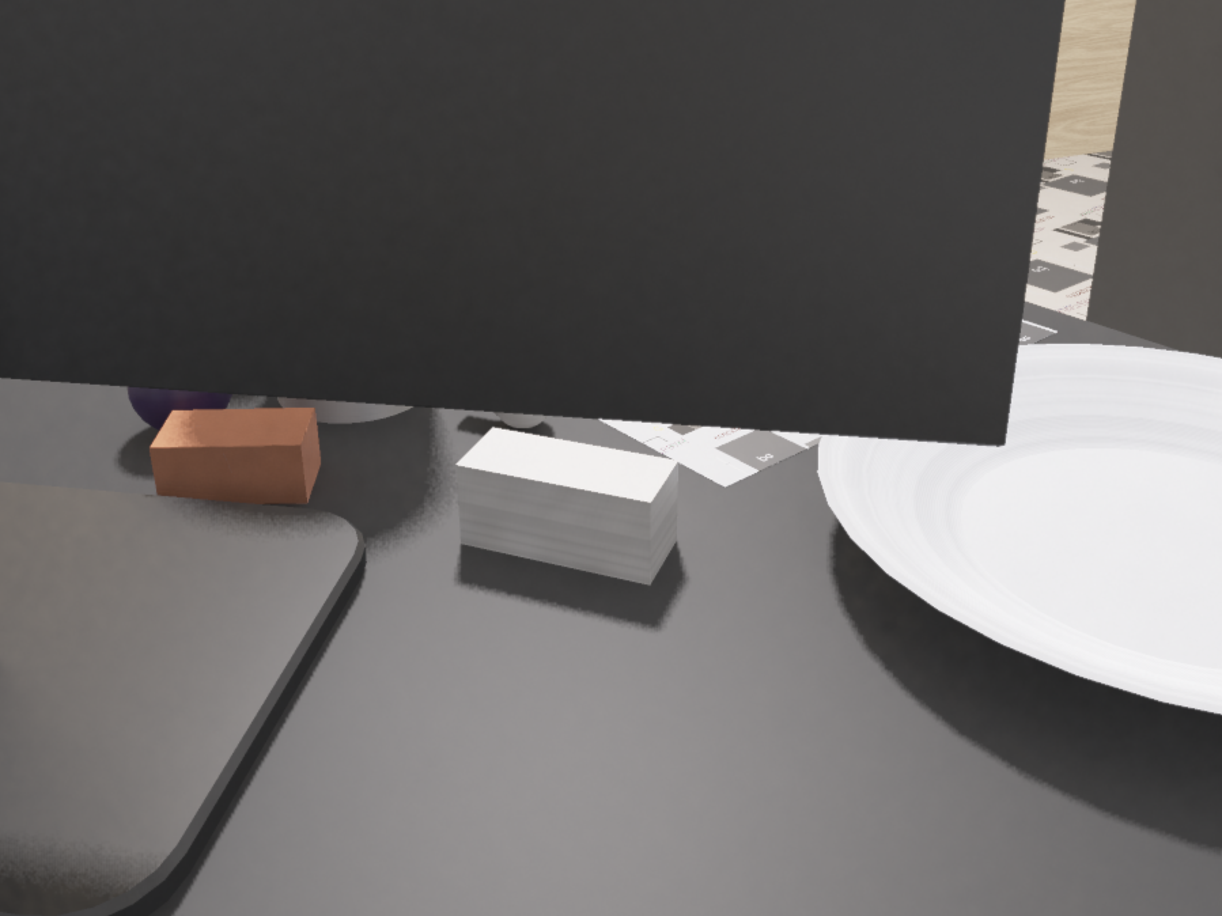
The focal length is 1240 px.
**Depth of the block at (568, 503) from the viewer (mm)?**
385 mm

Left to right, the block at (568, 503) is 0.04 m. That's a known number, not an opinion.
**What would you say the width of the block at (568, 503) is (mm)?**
40 mm

